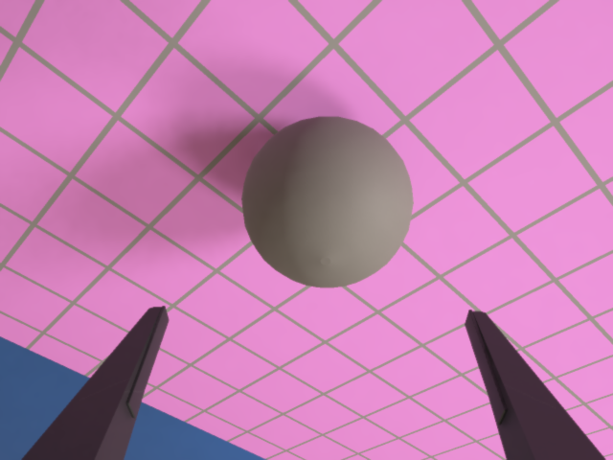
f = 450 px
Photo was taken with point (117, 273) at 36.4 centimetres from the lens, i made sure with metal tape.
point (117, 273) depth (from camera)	36.4 centimetres.
